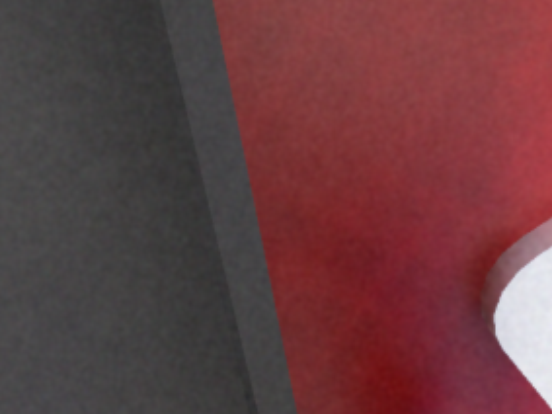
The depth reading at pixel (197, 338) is 8.4 cm.
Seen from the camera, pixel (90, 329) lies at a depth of 8.1 cm.
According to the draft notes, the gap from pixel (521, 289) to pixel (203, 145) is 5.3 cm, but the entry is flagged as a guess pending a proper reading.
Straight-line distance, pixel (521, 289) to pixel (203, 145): 5.4 cm.
